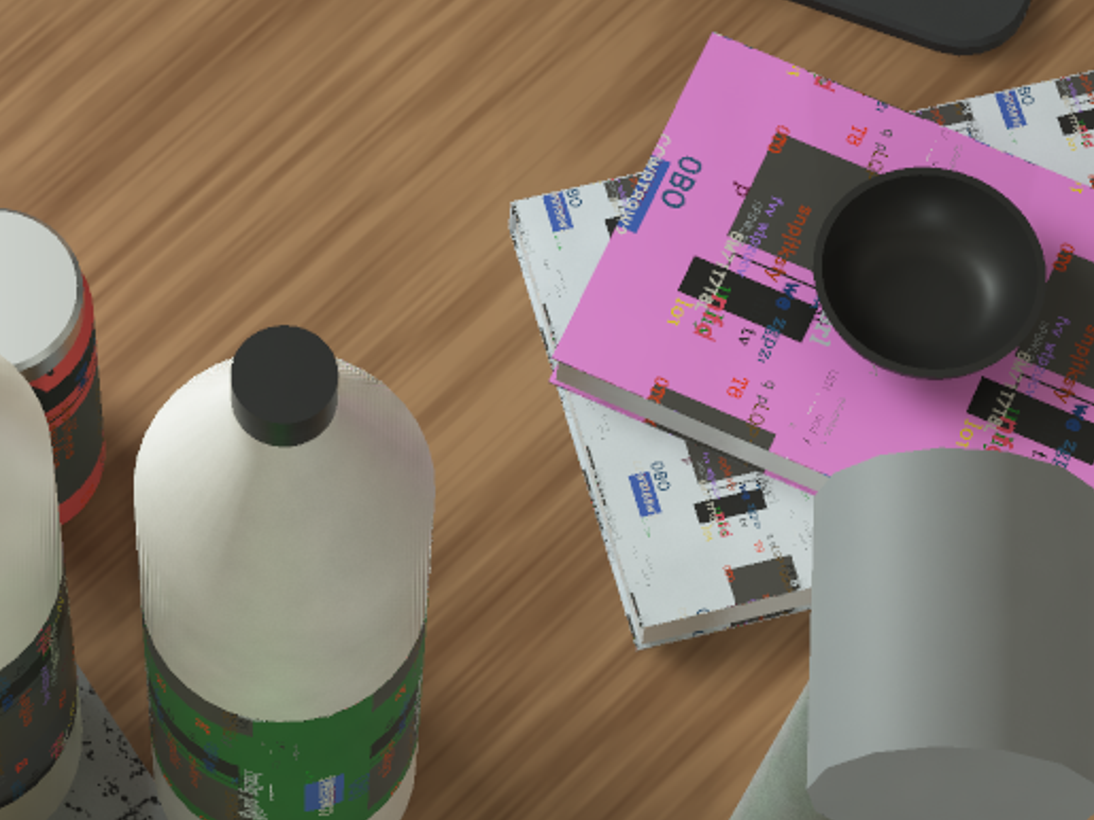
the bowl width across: 8 cm
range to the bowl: 164 cm
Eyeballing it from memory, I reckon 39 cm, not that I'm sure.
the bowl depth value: 164 cm
